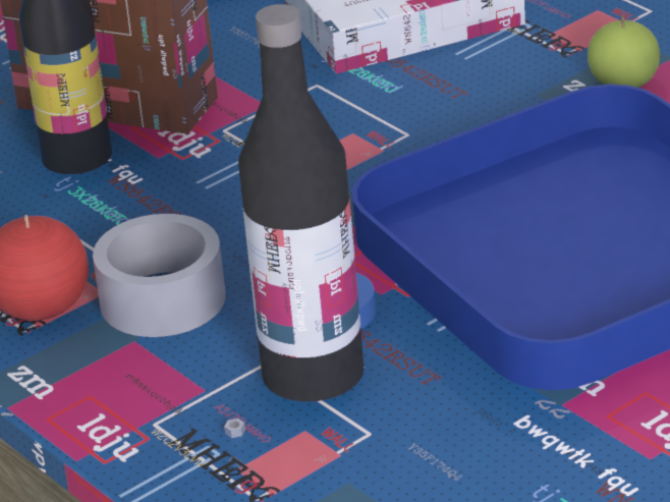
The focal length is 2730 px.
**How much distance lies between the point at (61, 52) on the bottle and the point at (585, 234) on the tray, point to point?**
0.45 m

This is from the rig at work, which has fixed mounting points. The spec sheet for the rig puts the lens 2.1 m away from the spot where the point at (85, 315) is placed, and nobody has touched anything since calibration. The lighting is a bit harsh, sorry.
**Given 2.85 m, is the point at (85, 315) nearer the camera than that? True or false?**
true

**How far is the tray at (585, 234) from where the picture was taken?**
2.13 m

